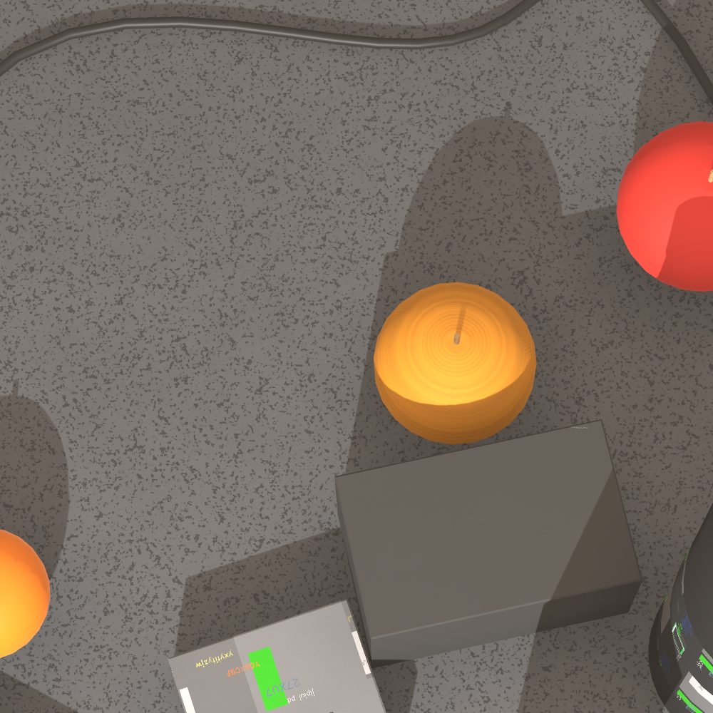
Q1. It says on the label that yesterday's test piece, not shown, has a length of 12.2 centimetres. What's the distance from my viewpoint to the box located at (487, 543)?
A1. Roughly 116.4 centimetres.

